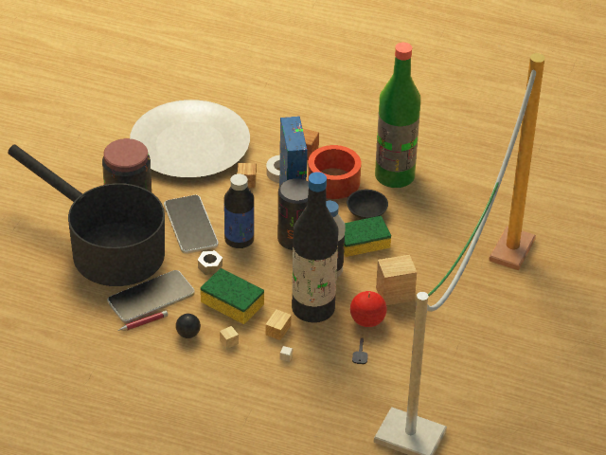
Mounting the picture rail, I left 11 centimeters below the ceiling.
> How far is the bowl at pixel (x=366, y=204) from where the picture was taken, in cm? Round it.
346 centimeters.
